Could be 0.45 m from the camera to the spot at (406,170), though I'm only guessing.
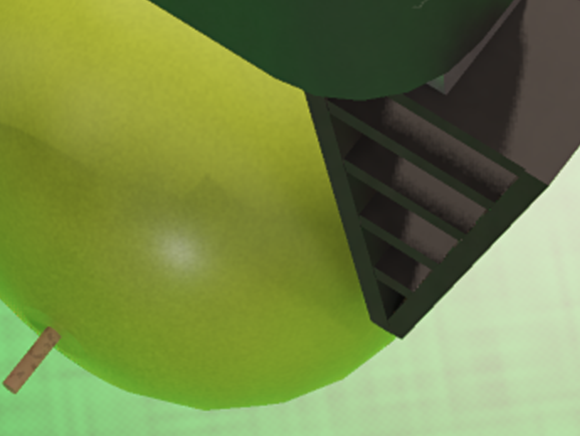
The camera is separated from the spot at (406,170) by 0.55 m.
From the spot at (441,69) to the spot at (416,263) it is 0.08 m.
